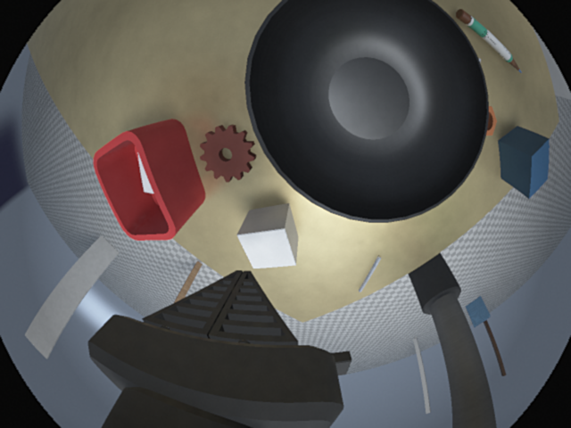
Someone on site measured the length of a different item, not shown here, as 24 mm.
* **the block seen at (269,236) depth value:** 168 mm.
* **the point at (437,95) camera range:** 109 mm.
